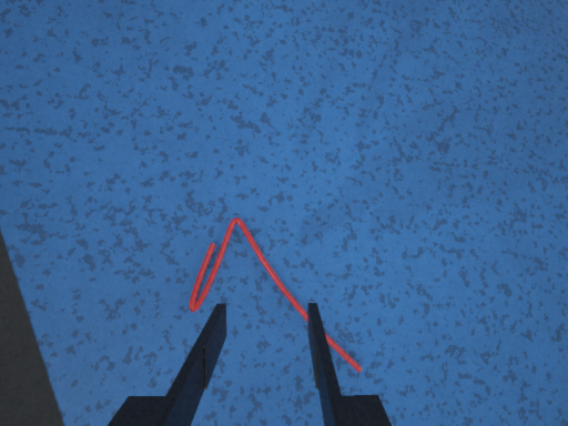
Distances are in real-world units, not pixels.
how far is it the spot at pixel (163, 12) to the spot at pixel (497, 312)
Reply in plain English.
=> About 427mm apart.
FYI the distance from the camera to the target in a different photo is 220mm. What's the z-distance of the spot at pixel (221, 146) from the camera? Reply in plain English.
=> That's 271mm.
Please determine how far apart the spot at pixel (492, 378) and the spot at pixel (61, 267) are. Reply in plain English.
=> That's roughly 378mm.
